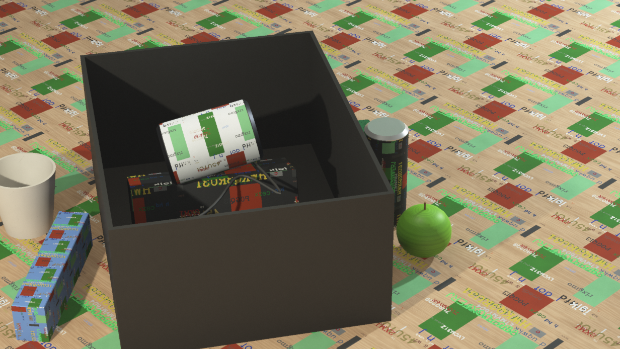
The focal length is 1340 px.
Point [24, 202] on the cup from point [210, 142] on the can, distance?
about 0.25 meters
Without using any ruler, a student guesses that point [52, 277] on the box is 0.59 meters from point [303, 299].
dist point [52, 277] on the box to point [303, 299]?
about 0.28 meters
